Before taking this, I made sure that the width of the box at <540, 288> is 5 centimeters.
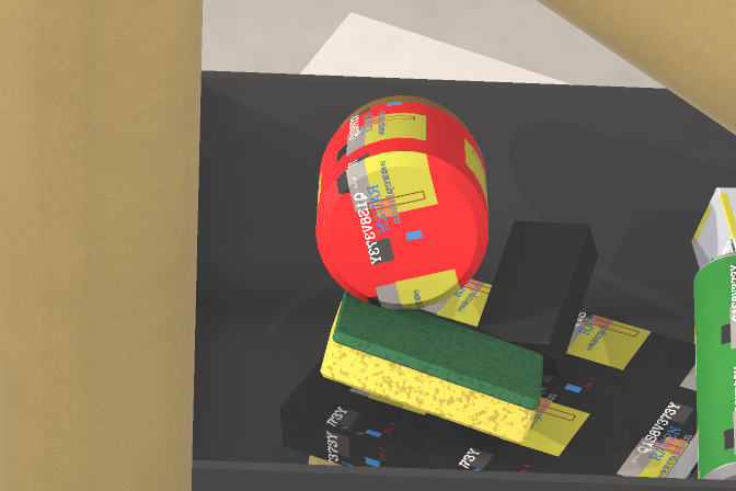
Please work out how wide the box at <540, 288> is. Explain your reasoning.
Physical size ≈ 5.0 cm (your figure)
There's nothing to calculate: the width is 5.0 cm.
